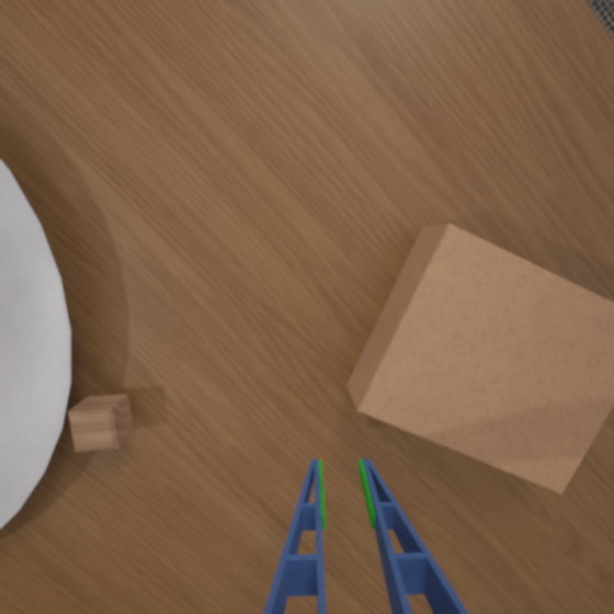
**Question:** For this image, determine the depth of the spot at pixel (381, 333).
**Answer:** ~16.2 cm

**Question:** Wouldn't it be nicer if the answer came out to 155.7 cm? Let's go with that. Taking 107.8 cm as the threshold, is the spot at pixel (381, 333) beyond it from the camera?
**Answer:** no

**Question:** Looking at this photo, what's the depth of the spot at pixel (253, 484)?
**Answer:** ~18.6 cm

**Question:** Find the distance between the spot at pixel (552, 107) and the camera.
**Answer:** ~16.4 cm

